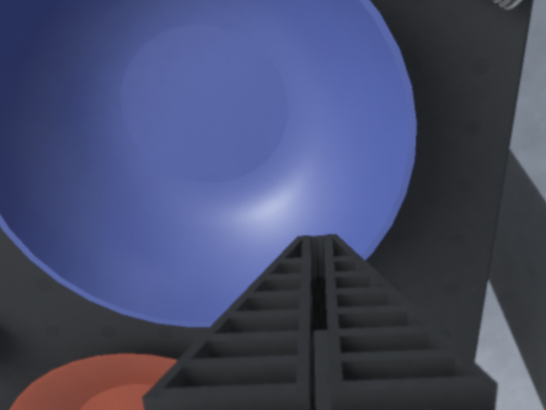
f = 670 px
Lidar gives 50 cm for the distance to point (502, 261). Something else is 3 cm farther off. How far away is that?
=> 53 cm
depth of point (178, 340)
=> 31.8 cm
